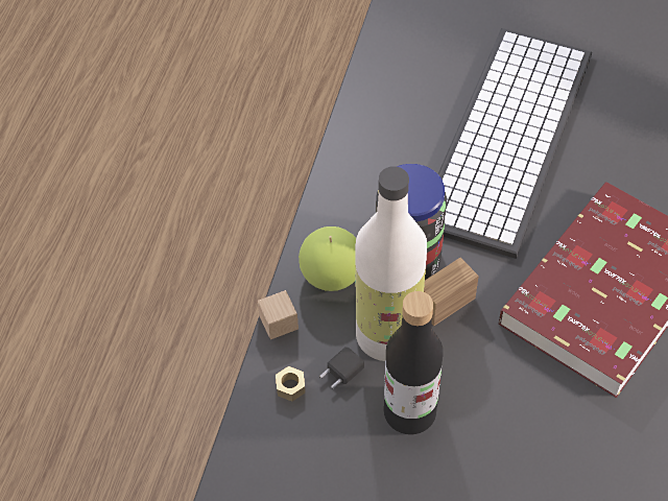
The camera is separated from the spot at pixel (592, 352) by 1.41 metres.
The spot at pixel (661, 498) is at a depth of 1.34 metres.
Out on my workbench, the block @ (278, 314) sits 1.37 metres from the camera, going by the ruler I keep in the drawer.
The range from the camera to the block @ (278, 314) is 1.37 metres.
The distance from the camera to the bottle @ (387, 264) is 1.22 metres.
